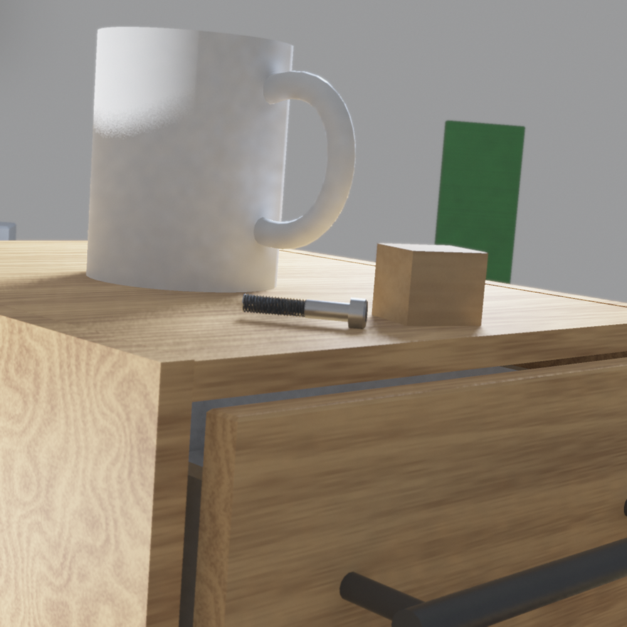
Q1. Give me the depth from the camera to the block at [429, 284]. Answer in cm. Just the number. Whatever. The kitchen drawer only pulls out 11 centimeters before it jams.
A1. 37.9

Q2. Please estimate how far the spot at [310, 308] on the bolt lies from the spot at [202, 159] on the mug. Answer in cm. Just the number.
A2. 8.6

